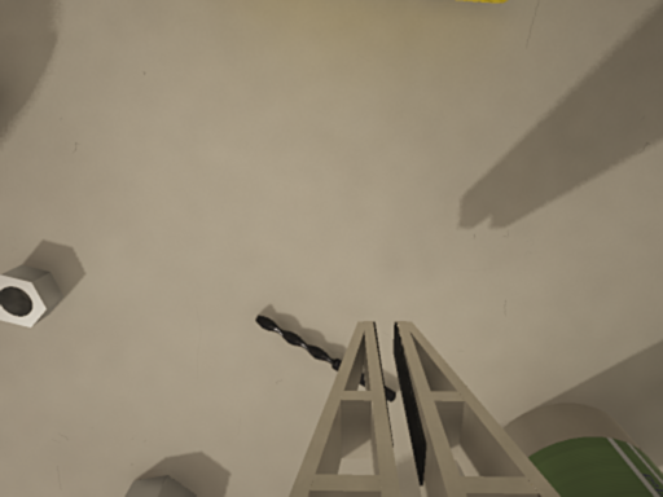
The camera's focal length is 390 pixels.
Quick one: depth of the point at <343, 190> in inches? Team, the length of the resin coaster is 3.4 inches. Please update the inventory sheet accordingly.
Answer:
4.5 inches
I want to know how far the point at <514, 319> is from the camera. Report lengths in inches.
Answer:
5 inches
